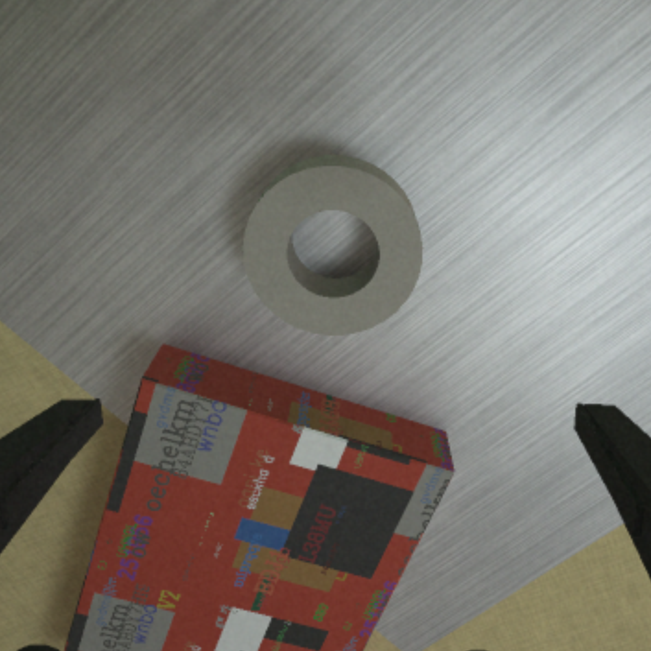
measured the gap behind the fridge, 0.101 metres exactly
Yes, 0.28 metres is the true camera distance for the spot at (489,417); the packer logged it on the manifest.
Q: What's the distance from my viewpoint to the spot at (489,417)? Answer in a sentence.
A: The camera sees the spot at (489,417) at a depth of 0.28 metres.
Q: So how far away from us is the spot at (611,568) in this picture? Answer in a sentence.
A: The camera is separated from the spot at (611,568) by 0.314 metres.
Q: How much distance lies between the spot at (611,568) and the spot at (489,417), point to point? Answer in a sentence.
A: The straight-line distance between the spot at (611,568) and the spot at (489,417) is 0.11 metres.
